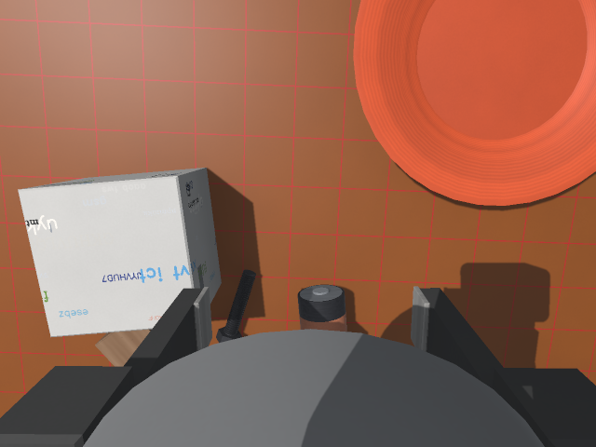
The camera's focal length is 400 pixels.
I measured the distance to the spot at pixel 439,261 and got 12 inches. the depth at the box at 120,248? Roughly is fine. Depth: 9 inches.
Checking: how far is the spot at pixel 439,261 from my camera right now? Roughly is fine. I'll go with the given 12 inches.
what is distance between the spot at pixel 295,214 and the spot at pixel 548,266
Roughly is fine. I get 8 inches.
